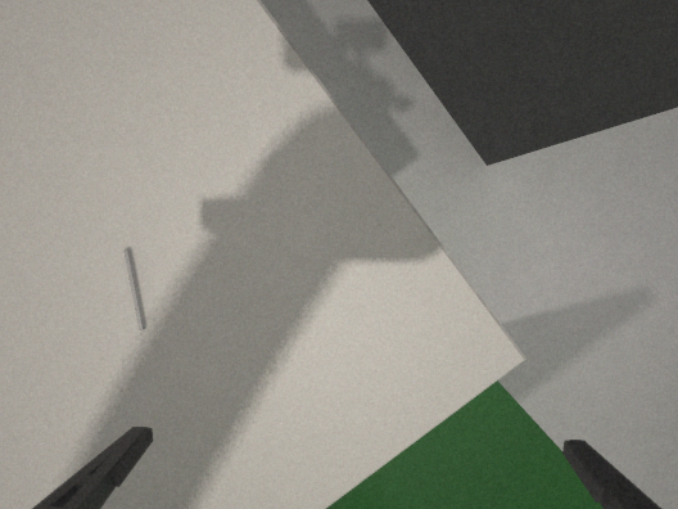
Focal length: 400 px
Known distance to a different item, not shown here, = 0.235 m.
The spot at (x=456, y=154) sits 1.062 m from the camera.
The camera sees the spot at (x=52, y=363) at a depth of 0.232 m.
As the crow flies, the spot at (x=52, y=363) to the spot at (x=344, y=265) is 0.173 m.
